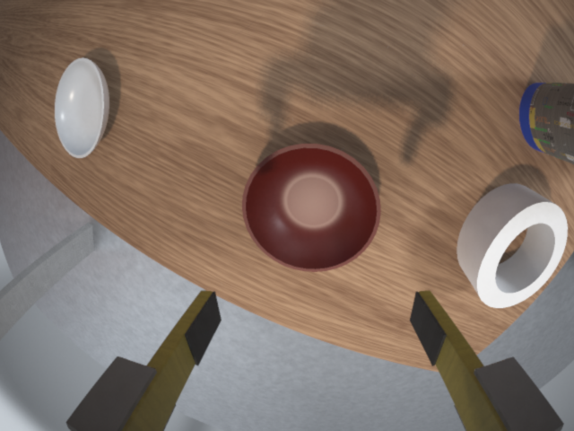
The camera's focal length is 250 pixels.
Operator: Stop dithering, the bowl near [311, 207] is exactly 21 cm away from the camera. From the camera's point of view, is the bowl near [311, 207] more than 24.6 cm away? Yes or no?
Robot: No.
